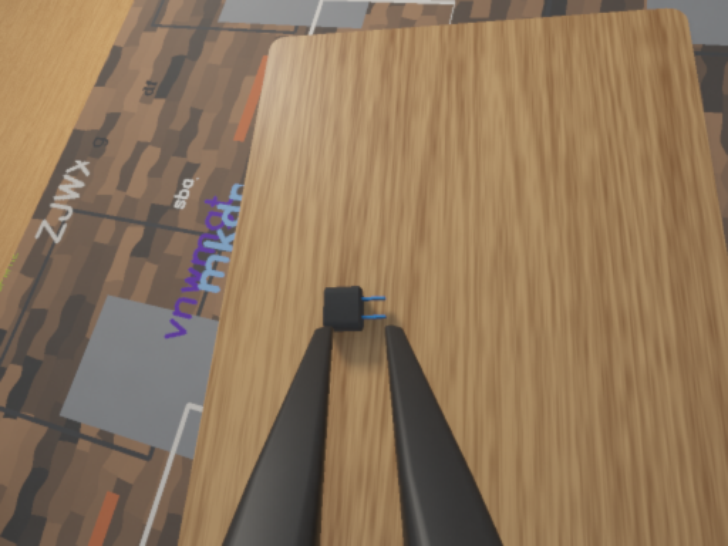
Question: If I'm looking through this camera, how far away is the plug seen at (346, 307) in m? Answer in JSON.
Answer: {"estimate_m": 0.261}

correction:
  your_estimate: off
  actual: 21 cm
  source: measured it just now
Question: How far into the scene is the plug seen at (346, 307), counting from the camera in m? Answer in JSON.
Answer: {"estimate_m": 0.21}

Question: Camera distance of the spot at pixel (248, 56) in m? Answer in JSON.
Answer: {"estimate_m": 0.291}

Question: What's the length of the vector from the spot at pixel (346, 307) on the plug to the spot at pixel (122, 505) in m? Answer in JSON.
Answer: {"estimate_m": 0.164}

